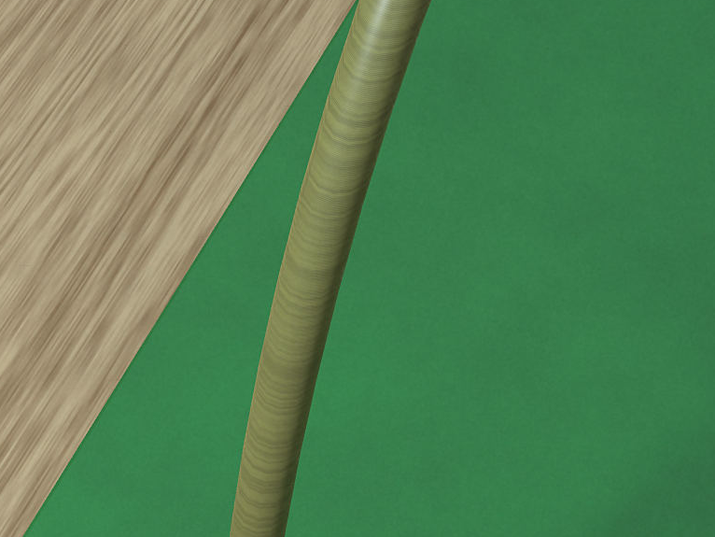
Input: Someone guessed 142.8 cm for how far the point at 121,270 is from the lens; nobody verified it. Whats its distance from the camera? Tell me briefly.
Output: Maybe 163.3 cm.
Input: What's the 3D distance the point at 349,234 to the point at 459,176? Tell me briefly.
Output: ~43 cm
